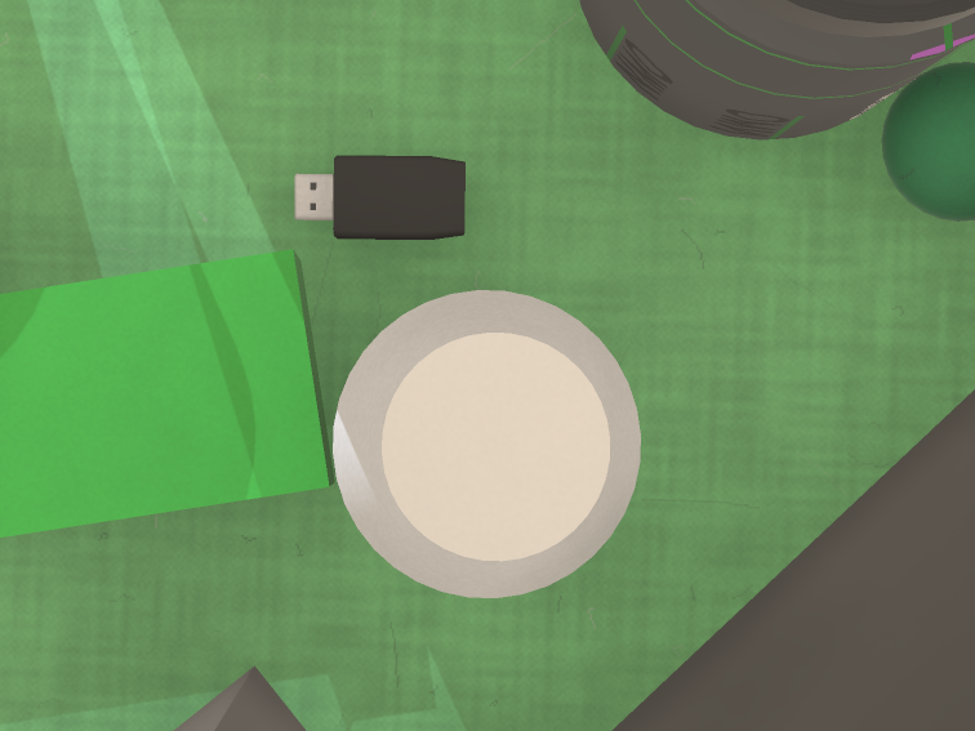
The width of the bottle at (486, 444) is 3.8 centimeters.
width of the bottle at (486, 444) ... 3.8 centimeters
